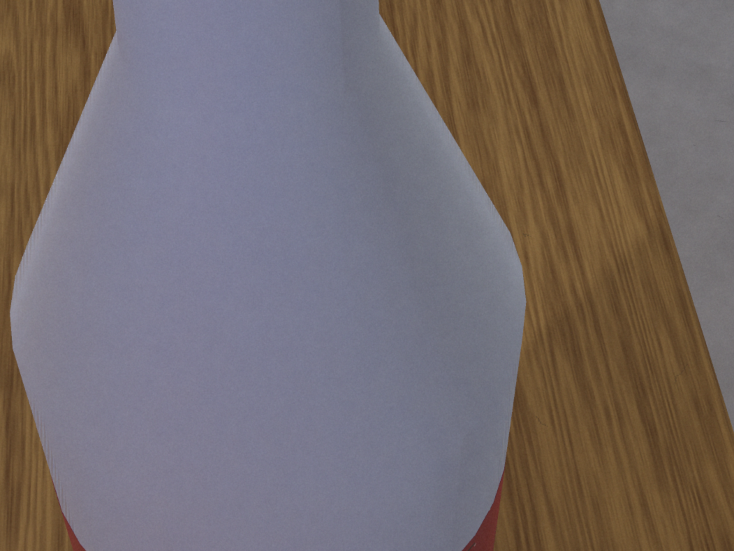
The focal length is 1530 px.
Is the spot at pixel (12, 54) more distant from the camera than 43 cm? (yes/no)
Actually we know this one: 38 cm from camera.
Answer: no
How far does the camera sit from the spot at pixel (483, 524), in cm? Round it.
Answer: around 18 cm
